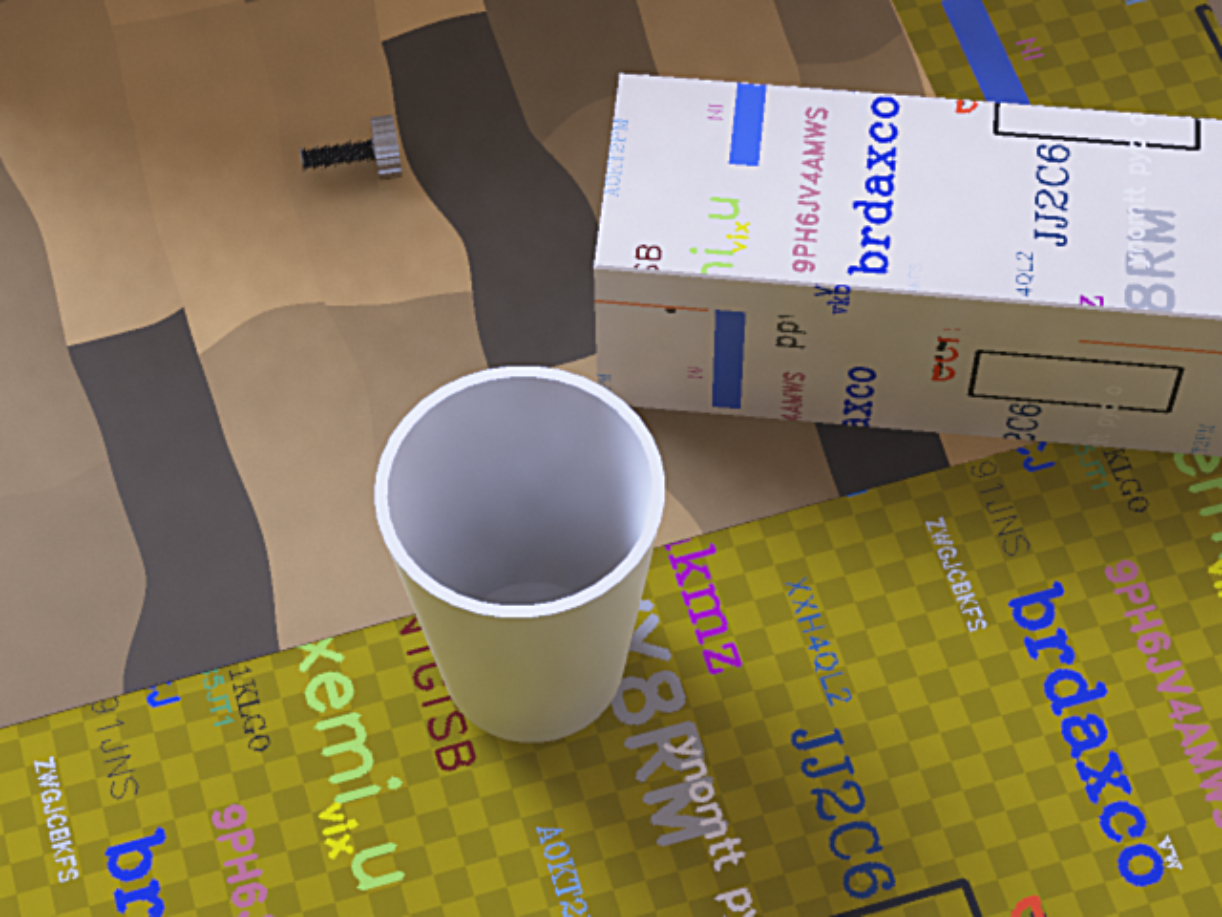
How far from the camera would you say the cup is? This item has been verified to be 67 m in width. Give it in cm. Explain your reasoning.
67 m can't be right, so I'll go by the picture.
True size ≈ 6.7 cm
Edge pixels: (378, 517), (643, 581)
Size in the image = sqrt((643 - 378)^2 + (581 - 517)^2) = 273 px
Focal length ≈ 2830 px
Depth = focal length * true size / size in the image = 2830 * 6.7 / 273 = 69.5 cm
